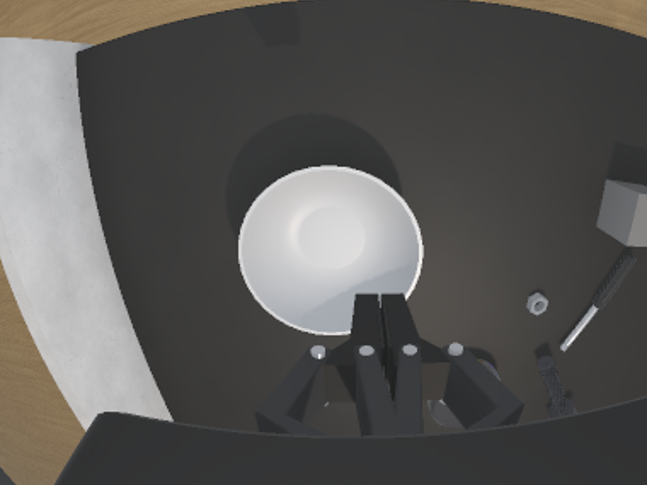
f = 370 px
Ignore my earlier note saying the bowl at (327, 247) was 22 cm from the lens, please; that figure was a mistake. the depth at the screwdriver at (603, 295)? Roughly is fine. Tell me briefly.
The screwdriver at (603, 295) has a depth from the camera of 31 cm.
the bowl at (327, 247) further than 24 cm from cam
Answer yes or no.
yes
